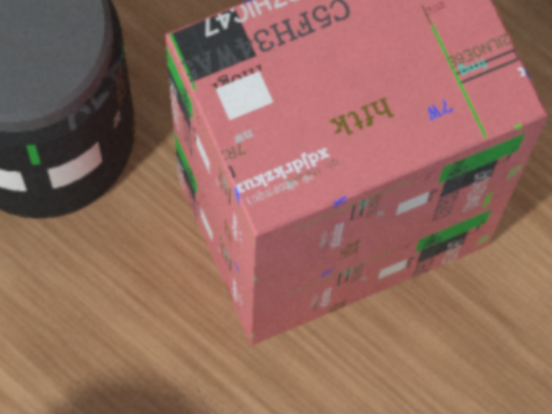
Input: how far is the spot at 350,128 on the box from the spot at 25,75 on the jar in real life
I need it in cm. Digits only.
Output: 11.3
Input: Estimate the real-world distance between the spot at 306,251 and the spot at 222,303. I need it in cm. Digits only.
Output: 12.1
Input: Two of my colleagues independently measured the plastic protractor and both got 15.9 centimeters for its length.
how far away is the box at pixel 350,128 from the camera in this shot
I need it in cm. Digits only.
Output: 65.1
